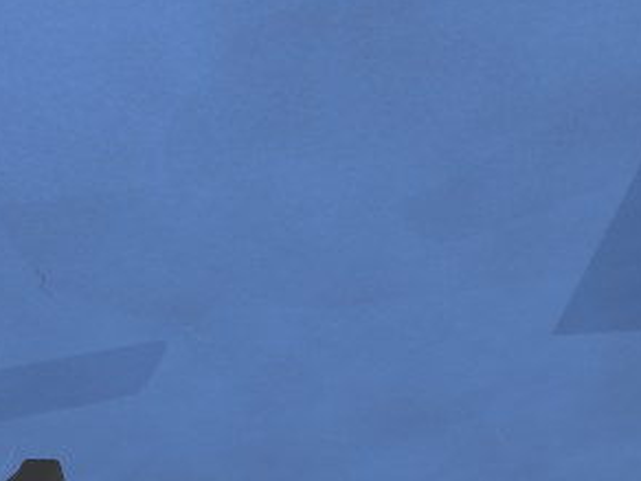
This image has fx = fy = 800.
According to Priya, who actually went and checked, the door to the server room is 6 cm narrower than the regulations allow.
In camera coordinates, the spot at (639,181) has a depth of 14.3 cm.
